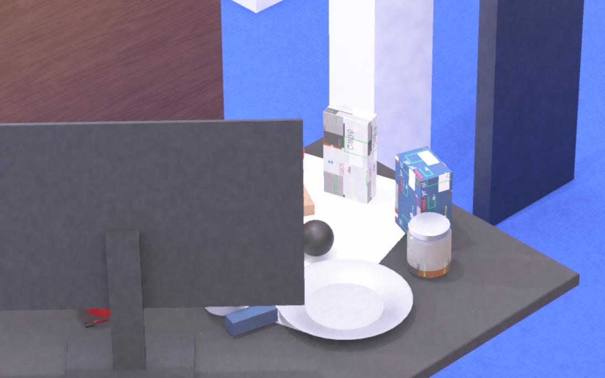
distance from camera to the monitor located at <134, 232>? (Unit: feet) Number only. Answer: 14.7
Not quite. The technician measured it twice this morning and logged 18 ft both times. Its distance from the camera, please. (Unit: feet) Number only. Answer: 18
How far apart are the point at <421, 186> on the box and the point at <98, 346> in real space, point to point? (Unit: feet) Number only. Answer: 2.6
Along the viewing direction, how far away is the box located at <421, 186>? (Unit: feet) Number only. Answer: 19.4
